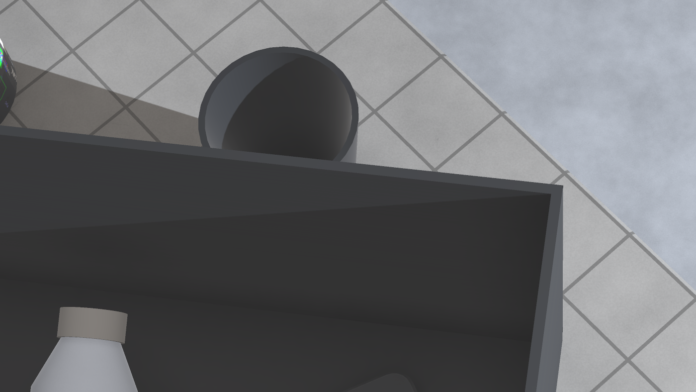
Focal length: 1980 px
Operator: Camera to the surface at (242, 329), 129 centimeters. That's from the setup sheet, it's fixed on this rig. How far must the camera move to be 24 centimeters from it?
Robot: 105 centimeters
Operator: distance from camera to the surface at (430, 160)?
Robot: 133.2 centimeters
